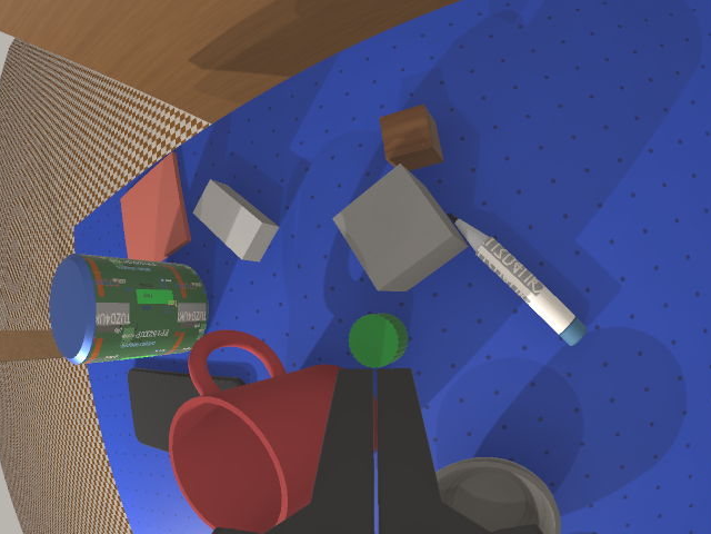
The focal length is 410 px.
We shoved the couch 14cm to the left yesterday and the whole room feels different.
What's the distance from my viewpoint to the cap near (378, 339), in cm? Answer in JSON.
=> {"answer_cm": 22.7}
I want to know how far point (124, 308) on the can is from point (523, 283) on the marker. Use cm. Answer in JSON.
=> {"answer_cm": 23.9}
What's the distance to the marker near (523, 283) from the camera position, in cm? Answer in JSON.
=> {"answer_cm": 19.9}
